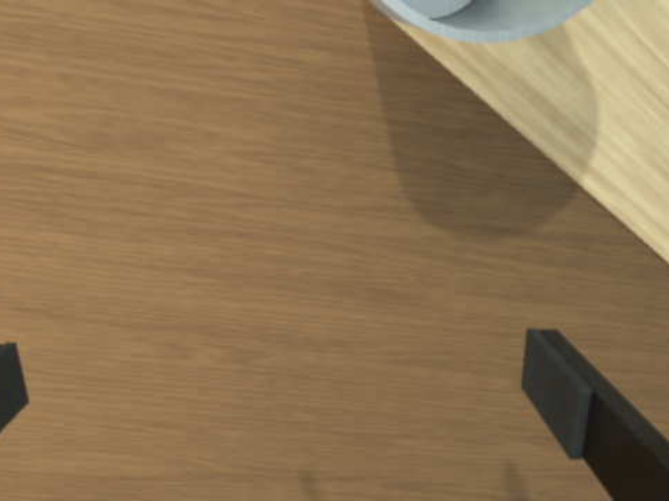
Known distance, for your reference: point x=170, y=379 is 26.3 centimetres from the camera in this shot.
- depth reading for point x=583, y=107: 22.8 centimetres
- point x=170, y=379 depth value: 26.3 centimetres
